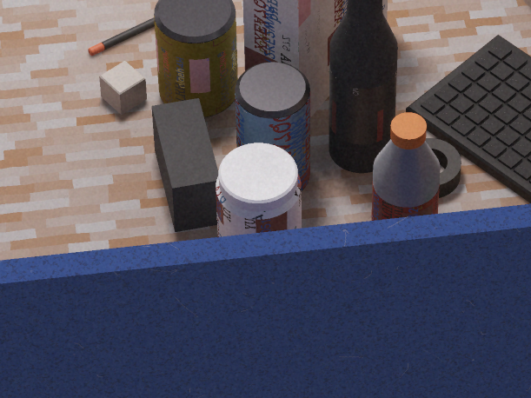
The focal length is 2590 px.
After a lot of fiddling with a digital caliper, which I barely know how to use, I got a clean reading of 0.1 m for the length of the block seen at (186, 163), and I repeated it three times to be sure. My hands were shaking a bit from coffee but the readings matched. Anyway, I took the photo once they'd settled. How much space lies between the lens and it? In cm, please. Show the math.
Real size = 10.0 cm (from the question)
Edges: (172, 102), (202, 227)
Size in pixels = √((202 − 172)² + (227 − 102)²) = 129 px
Distance from the camera = focal length × real size ÷ size in pixels = 2590 × 10.0 ÷ 129 = 200.8 cm
